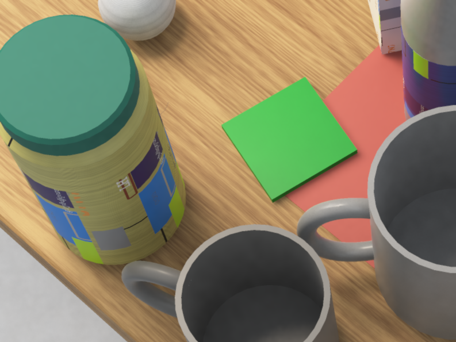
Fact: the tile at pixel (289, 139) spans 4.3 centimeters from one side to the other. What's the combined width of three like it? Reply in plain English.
Going by the figure you gave, it's 12.9 centimeters.
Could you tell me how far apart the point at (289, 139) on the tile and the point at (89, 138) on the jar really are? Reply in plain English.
It comes to 13.4 centimeters.
